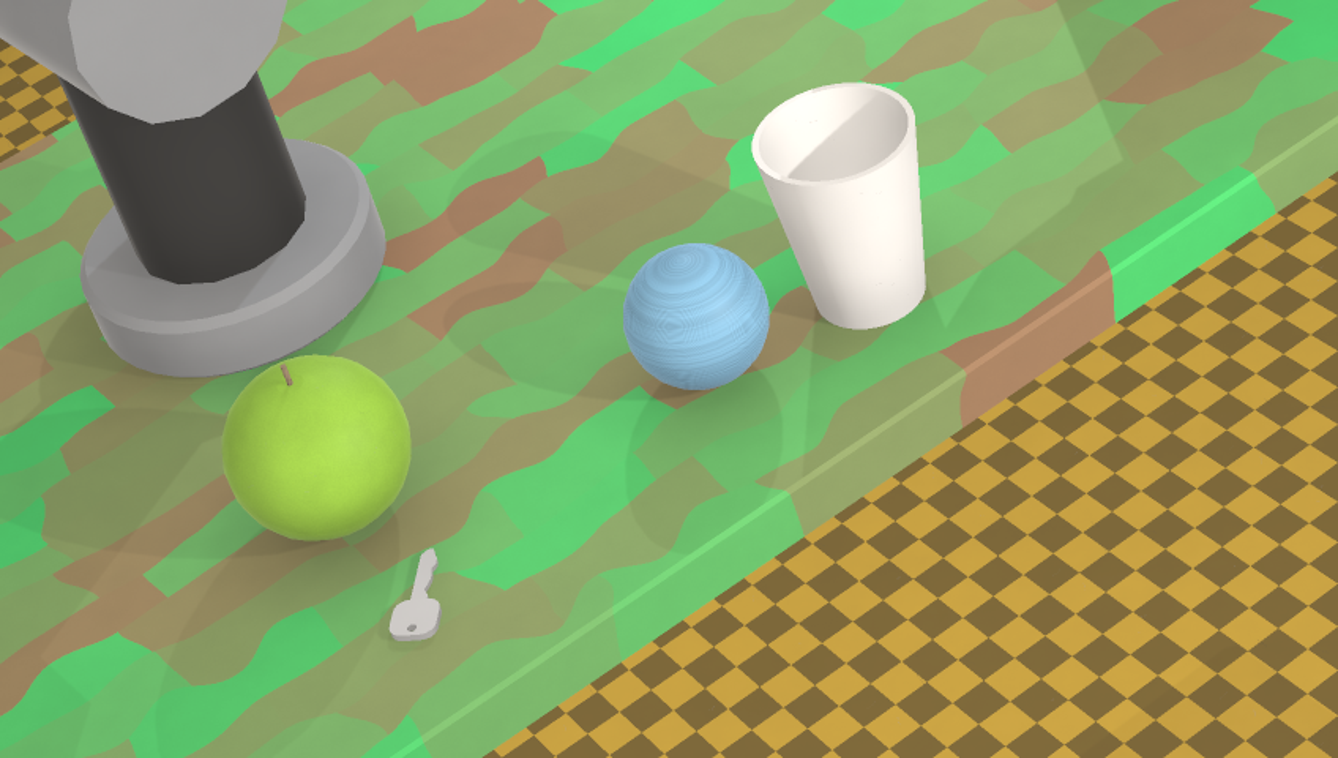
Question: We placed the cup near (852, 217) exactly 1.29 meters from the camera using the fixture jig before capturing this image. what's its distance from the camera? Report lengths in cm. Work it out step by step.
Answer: Depth ≈ 129.0 cm (from the question)
So the depth is 129.0 cm.
